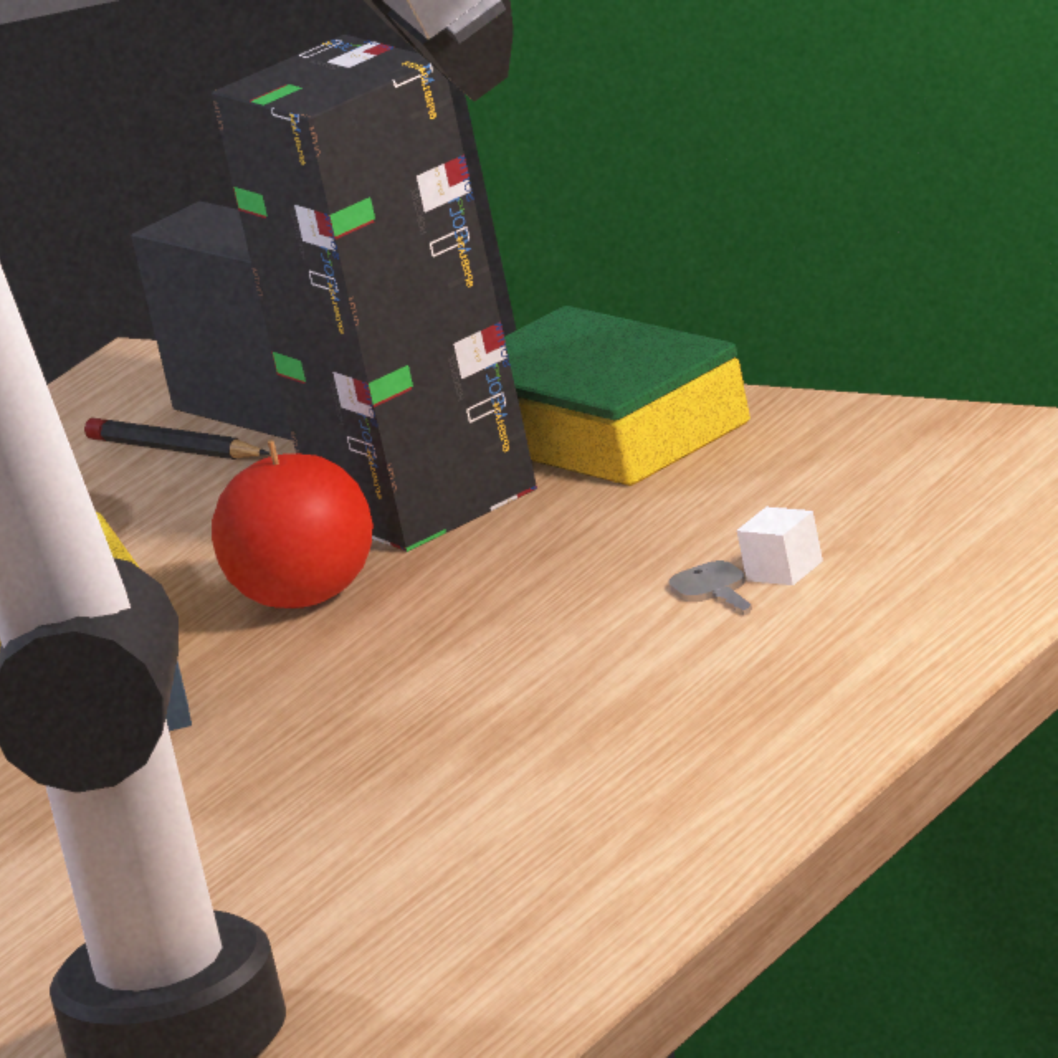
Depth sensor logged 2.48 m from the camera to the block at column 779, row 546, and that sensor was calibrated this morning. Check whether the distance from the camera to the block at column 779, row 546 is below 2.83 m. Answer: yep
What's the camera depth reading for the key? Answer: 2.49 m
